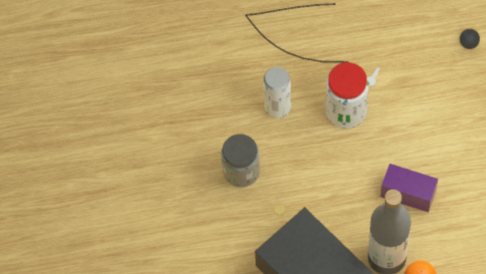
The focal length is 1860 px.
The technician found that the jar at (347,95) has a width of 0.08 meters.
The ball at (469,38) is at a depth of 3.76 meters.
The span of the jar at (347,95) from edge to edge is 0.08 meters.
